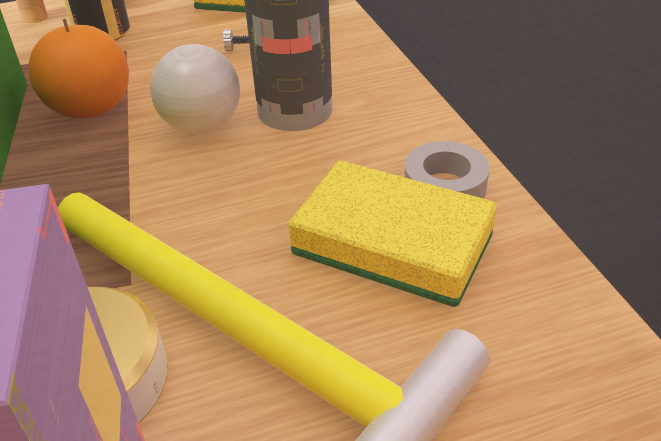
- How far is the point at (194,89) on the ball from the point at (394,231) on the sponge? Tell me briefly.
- 7.4 inches or so.
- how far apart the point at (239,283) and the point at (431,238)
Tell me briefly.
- Estimated: 4.7 inches.
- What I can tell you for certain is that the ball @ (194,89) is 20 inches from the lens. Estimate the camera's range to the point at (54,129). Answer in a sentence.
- That's 22.3 inches.
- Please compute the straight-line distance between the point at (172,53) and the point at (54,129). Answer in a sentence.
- It comes to 4.9 inches.
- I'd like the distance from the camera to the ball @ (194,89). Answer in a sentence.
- That's 20 inches.
